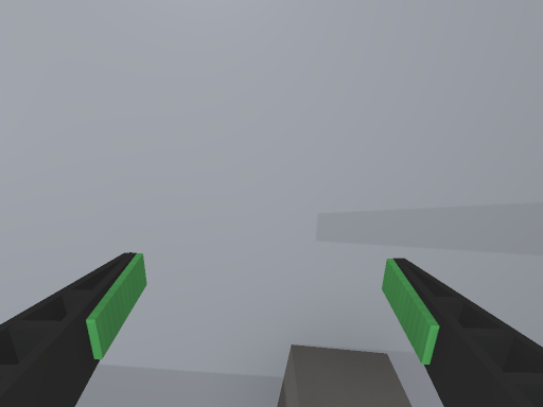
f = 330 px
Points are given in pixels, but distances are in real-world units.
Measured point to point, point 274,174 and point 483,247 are 9.3 cm apart.
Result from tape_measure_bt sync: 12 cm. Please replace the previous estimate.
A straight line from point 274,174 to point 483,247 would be 12 cm long.
